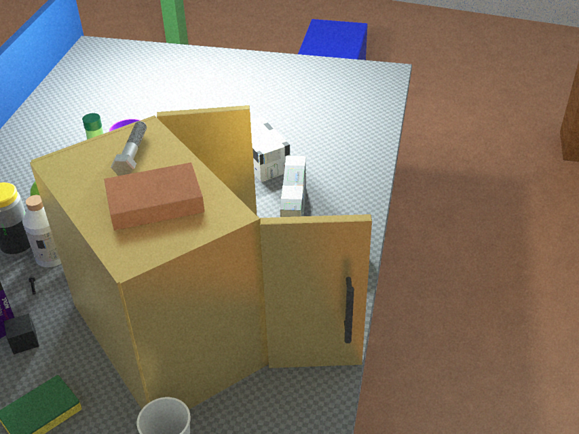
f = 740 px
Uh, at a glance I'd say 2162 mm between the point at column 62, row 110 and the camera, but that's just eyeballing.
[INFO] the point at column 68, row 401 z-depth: 1154 mm
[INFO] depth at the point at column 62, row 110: 1824 mm
